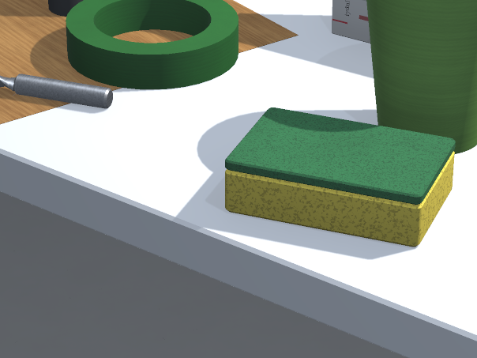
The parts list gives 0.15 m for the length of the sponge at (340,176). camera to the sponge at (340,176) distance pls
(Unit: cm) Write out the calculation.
Real size ≈ 15.0 cm (from the question)
Endpoints: (227, 156), (447, 195)
Size in pixels = √((447 − 227)² + (195 − 156)²) = 223 px
Focal length ≈ 1800 px
Distance = focal length × real size / size in pixels = 1800 × 15.0 / 223 = 121.1 cm
